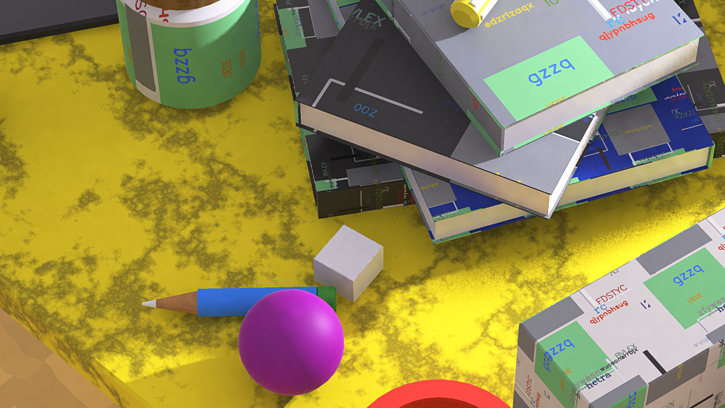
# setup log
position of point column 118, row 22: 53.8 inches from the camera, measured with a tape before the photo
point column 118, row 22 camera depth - 53.8 inches.
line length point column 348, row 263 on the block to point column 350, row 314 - 1.1 inches.
